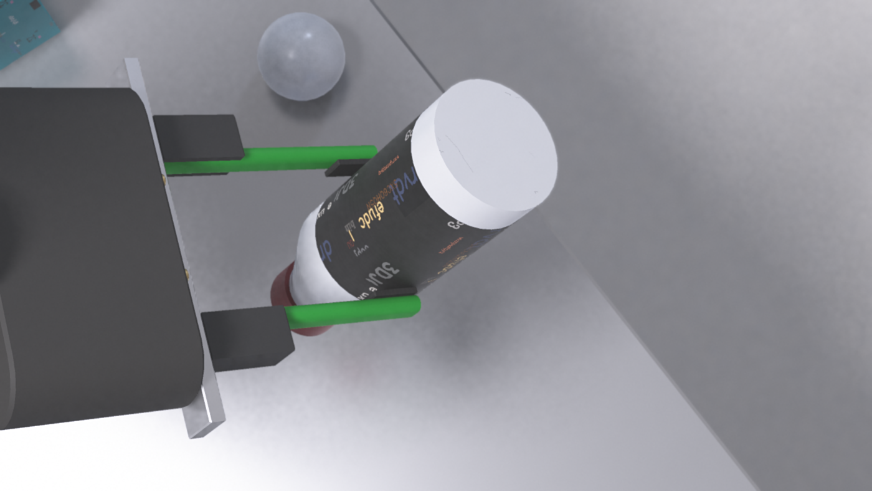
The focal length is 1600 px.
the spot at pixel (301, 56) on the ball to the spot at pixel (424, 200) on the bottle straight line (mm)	248
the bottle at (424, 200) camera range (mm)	533
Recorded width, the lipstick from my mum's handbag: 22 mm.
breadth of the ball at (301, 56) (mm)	42
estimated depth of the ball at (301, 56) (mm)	762
